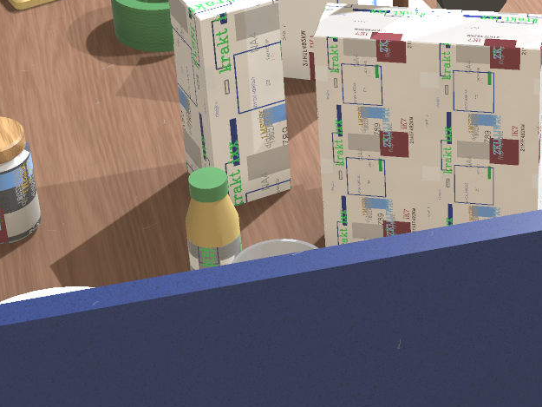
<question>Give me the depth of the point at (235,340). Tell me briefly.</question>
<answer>Somewhere near 1084 mm.</answer>
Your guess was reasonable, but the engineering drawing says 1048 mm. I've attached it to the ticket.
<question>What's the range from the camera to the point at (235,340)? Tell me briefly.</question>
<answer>Based on your figure, 1048 mm.</answer>
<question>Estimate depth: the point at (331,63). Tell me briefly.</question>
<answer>1397 mm from the camera.</answer>
